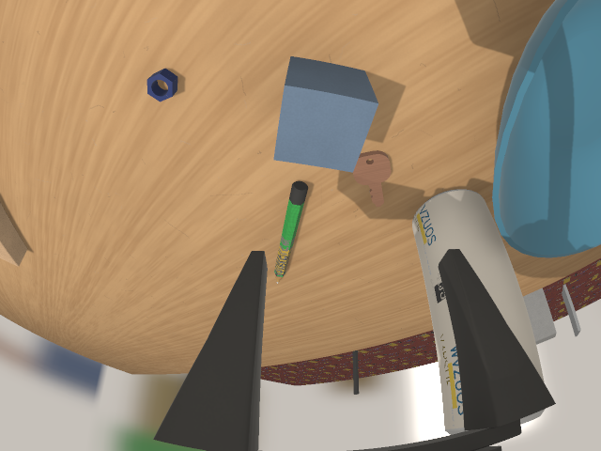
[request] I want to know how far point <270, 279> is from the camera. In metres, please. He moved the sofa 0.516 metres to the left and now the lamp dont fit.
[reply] Approximately 0.252 metres.
